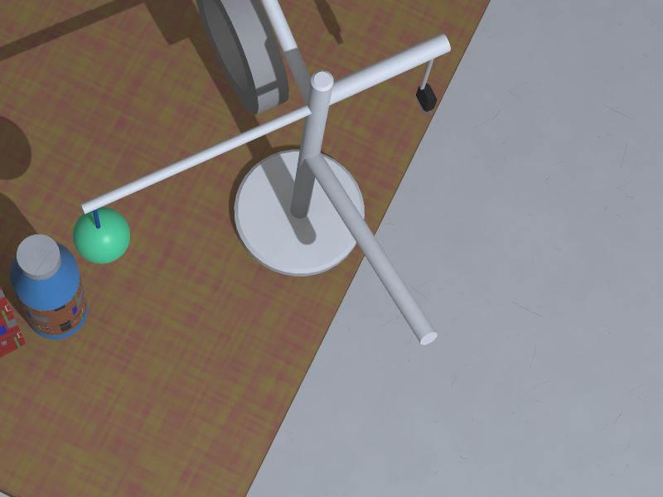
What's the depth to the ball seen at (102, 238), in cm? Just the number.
115.6
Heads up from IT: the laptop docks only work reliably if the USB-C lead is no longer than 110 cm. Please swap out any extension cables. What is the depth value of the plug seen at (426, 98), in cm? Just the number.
121.7
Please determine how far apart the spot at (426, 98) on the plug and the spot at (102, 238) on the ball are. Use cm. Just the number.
25.2
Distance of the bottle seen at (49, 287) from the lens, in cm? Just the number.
121.5
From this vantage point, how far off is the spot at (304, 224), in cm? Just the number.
136
